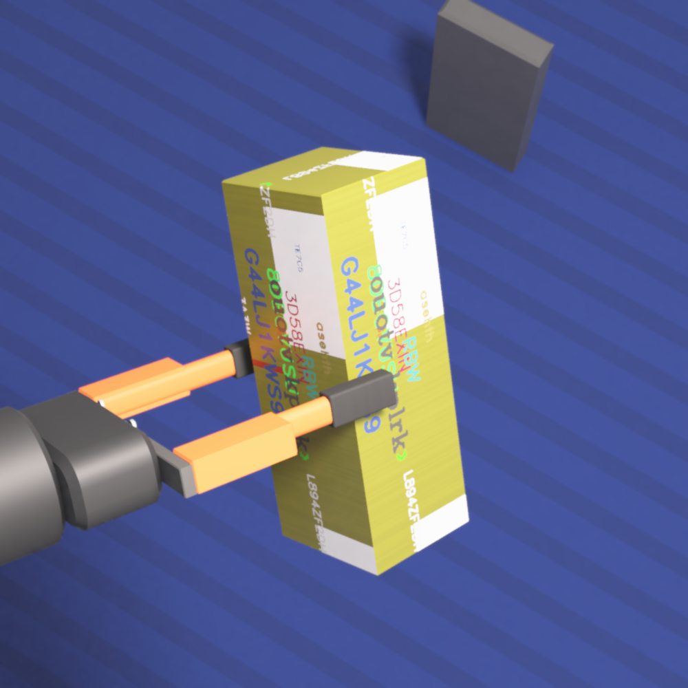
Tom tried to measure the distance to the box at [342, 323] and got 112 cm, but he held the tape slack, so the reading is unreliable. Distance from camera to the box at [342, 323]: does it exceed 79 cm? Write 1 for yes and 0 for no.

0

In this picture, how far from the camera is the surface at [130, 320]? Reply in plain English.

Along the camera's viewing axis, the surface at [130, 320] is 168.1 cm out.

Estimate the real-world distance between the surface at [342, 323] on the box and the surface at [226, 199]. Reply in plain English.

The vector from the surface at [342, 323] on the box to the surface at [226, 199] has a length of 8.7 cm.

